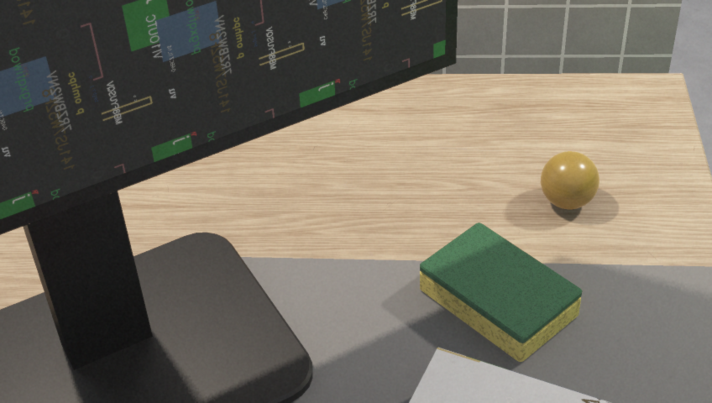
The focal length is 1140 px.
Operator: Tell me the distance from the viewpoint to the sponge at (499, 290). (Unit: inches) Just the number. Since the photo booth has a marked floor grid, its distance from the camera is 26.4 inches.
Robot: 26.4
